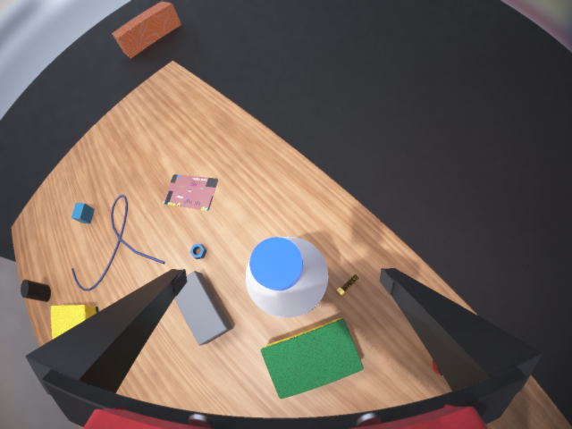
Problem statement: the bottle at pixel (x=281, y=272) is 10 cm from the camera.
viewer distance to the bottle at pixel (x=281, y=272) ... 10 cm
